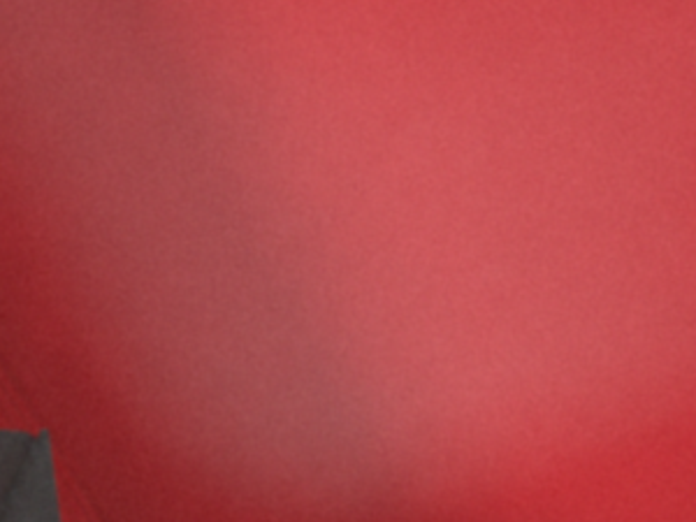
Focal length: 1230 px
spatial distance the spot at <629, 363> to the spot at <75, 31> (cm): 11
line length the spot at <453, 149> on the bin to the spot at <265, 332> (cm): 5
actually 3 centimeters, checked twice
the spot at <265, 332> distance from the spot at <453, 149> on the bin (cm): 3
